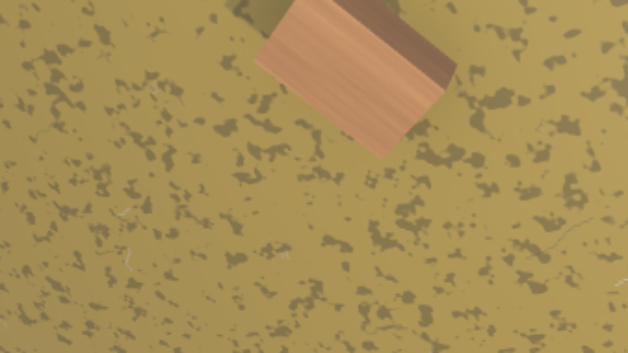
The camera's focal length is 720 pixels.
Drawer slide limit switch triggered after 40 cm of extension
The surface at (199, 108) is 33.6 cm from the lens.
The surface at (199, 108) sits 33.6 cm from the camera.
